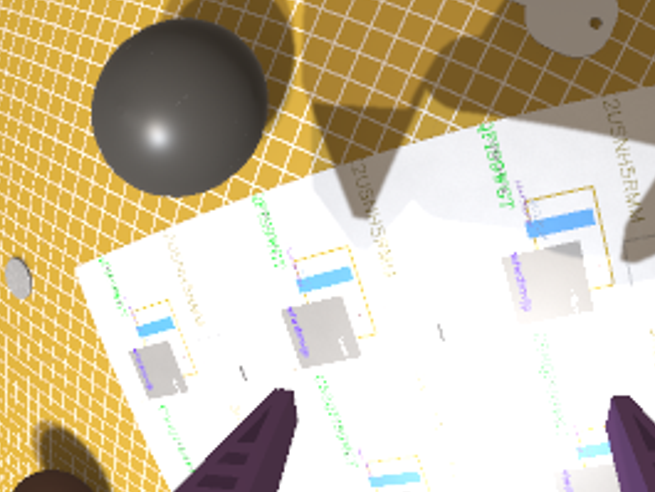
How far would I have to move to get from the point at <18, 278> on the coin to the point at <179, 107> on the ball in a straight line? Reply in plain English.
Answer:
Looks like 168 mm.
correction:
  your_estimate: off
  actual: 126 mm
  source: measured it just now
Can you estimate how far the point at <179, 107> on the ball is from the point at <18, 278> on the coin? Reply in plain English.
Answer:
126 mm
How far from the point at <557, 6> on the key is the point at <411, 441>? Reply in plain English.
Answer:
It comes to 120 mm.
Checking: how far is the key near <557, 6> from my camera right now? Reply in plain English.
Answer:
118 mm from the camera.
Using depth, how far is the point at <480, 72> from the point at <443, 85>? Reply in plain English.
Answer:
9 mm
